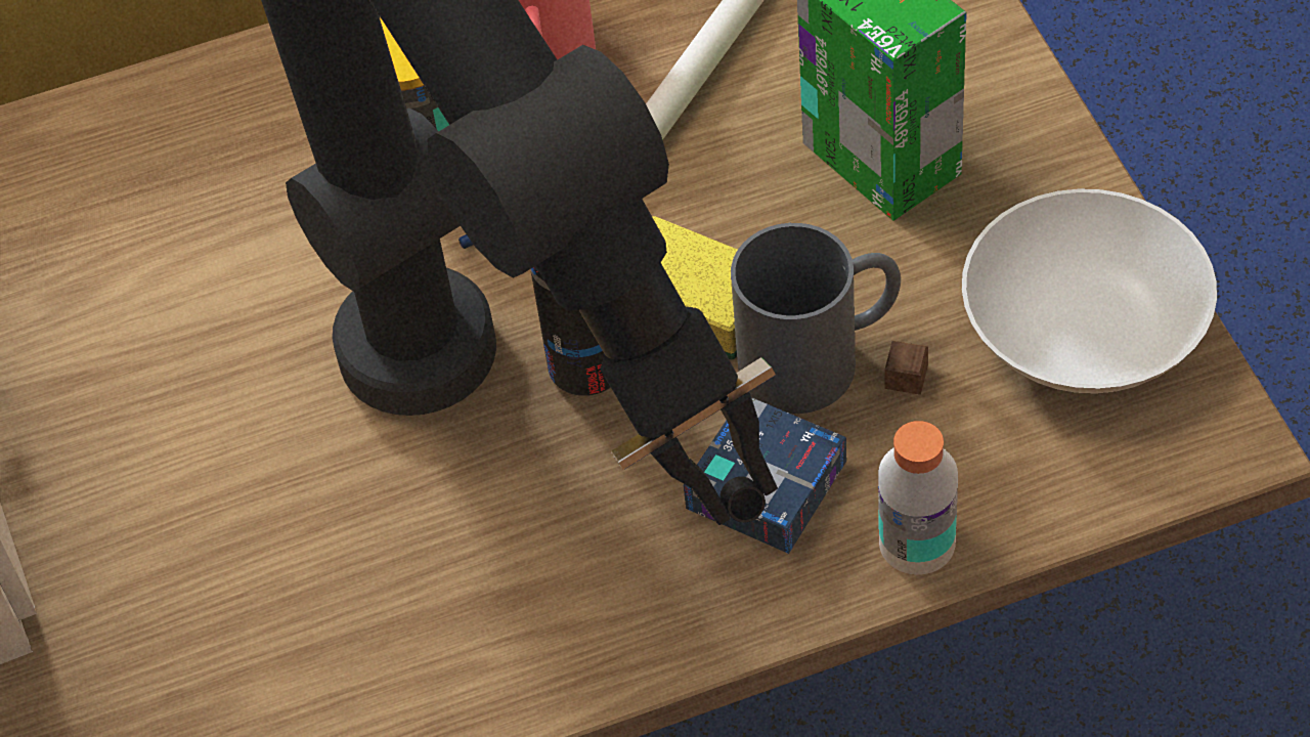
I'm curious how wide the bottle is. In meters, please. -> 0.05 metres
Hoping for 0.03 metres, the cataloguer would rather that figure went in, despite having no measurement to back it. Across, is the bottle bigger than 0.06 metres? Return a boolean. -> false
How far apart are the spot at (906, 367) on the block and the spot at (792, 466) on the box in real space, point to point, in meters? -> 0.11 metres
